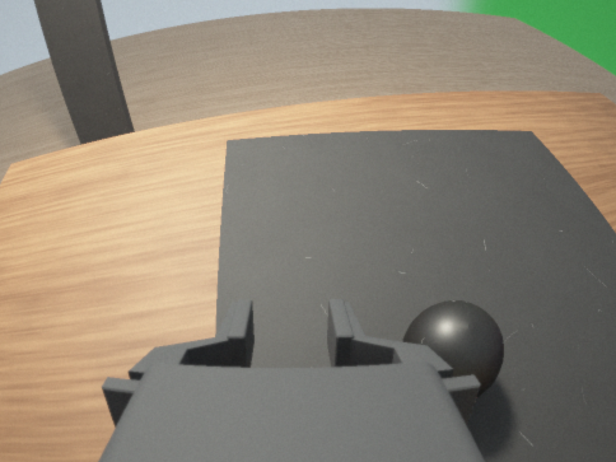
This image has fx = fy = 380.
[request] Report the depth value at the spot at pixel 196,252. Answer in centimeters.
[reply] 27.3
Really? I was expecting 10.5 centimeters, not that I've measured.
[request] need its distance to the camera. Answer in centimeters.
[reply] 27.3
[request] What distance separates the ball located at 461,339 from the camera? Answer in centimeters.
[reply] 16.3
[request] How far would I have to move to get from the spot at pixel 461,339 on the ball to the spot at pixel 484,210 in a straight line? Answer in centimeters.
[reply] 17.8
